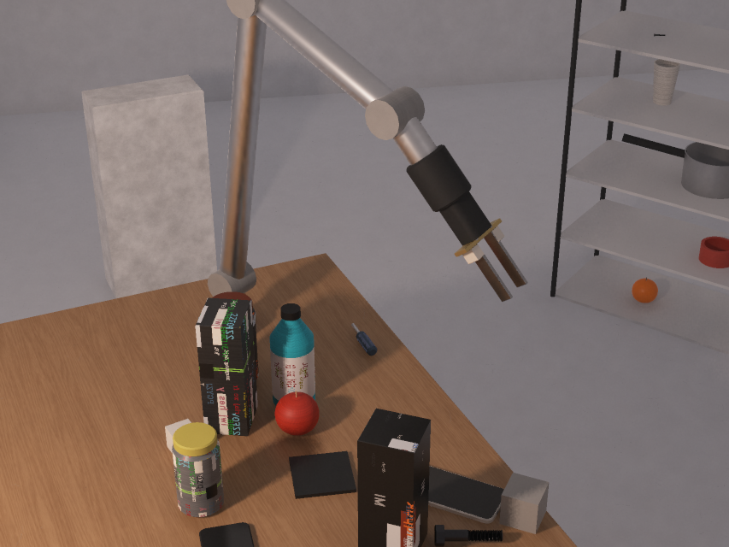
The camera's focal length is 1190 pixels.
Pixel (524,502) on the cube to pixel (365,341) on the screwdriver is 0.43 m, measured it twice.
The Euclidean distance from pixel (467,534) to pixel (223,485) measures 0.32 m.
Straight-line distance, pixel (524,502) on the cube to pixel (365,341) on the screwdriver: 0.43 m.
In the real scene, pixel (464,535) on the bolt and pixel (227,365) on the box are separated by 0.37 m, point to point.
